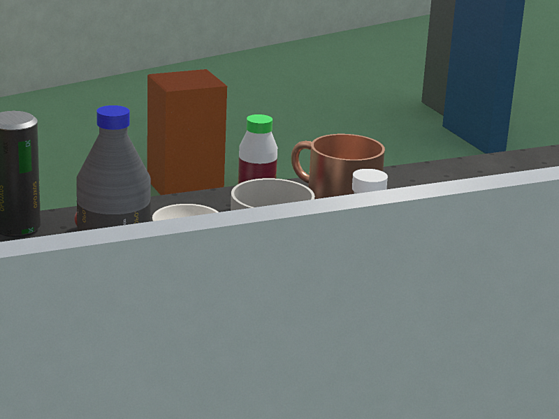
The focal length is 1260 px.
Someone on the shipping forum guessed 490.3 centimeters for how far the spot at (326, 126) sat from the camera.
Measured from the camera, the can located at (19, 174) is 138.4 centimeters away.
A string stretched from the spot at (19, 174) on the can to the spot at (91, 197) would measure 25.1 centimeters.
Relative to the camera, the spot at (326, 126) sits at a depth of 457.6 centimeters.
